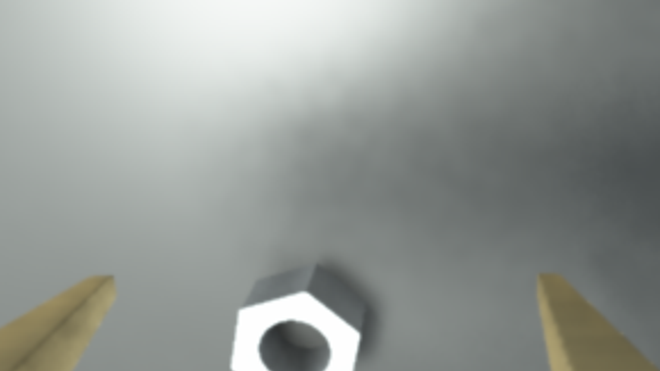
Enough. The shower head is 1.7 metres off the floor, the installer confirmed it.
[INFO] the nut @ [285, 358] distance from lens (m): 0.22
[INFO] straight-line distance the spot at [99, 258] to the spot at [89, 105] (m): 0.05
